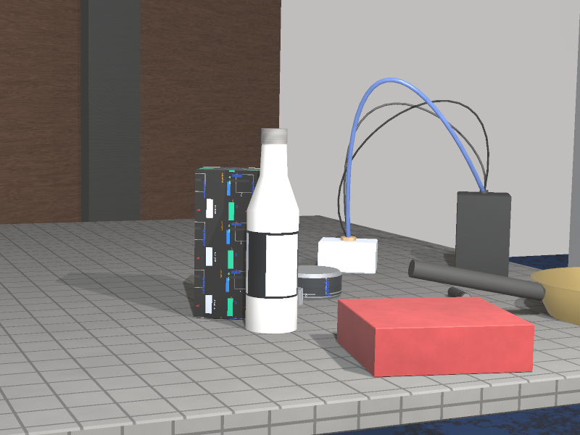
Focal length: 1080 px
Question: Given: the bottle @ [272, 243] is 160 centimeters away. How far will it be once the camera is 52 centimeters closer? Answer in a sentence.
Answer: That comes to 108 centimeters.

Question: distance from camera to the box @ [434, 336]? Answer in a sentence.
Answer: The camera is 137.7 centimeters from the box @ [434, 336].

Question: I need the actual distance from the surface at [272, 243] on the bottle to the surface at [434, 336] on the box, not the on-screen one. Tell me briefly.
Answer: 32.8 centimeters

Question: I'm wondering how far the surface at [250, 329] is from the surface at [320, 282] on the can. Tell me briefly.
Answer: 28.7 centimeters

